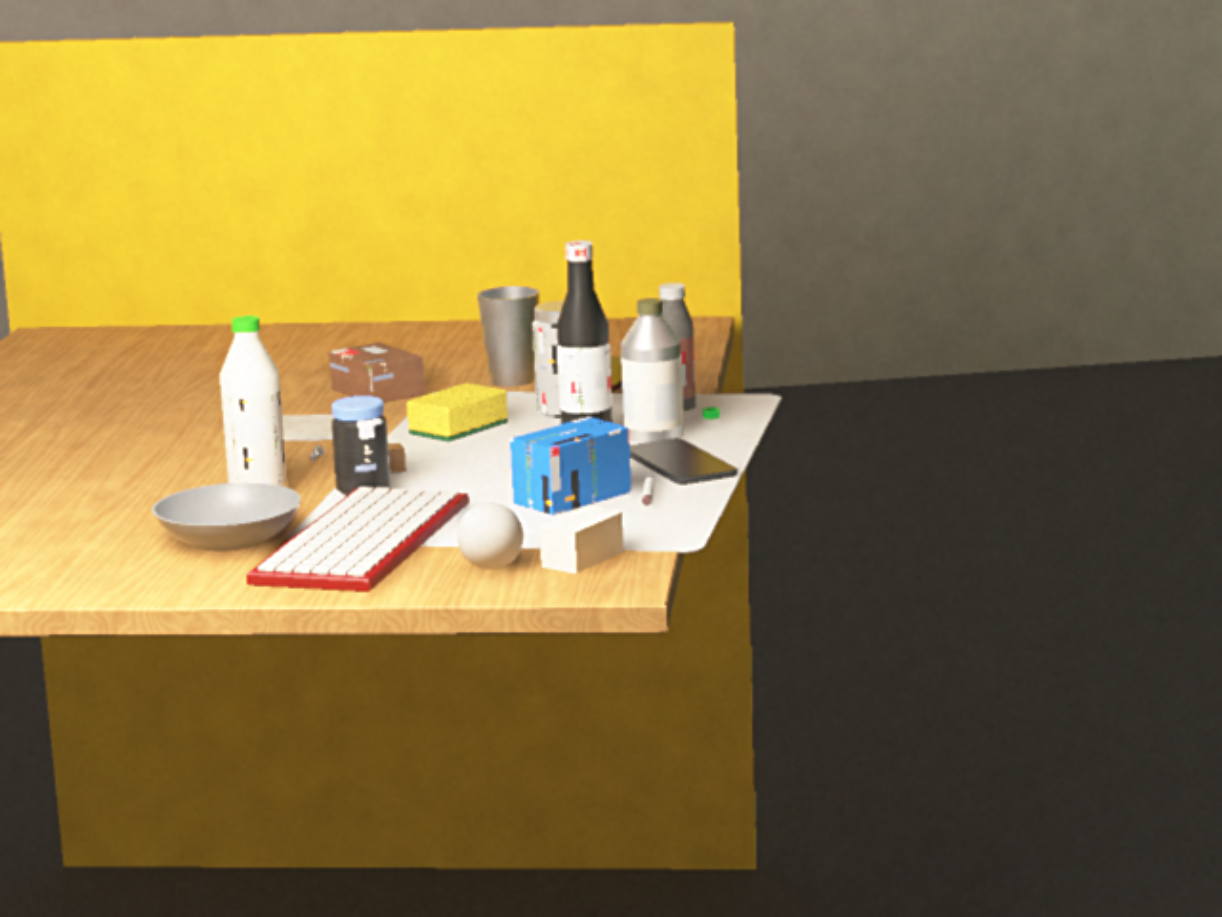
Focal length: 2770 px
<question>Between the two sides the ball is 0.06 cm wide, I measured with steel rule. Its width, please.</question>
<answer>That 0.06 cm doesn't fit this picture. I'd estimate 0.06 meters.</answer>
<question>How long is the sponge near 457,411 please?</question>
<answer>0.12 meters</answer>
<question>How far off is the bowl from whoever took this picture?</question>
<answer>2.94 meters</answer>
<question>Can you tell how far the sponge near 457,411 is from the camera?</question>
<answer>3.23 meters</answer>
